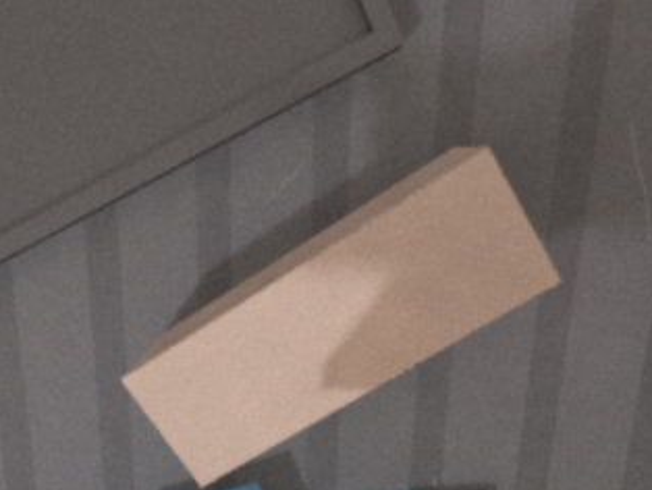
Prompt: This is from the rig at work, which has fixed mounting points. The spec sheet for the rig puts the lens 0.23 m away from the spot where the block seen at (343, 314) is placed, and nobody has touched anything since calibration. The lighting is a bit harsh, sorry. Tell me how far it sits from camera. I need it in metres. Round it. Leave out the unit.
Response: 0.23

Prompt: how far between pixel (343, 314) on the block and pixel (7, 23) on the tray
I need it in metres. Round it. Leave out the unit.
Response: 0.18

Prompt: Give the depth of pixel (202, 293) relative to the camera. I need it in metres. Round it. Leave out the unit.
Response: 0.29

